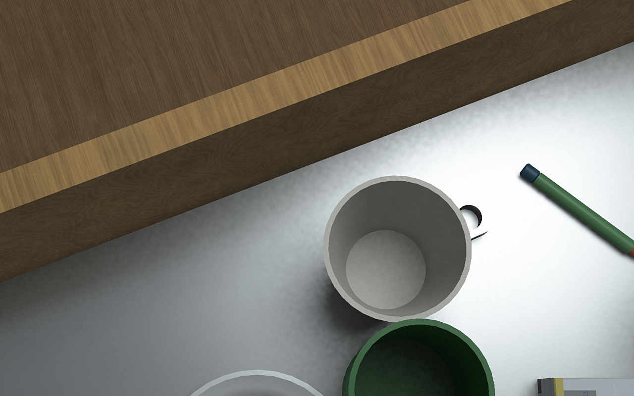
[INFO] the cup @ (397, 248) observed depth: 54 centimeters
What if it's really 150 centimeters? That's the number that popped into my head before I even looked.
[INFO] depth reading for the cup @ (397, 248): 54 centimeters
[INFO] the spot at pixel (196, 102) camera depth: 43 centimeters
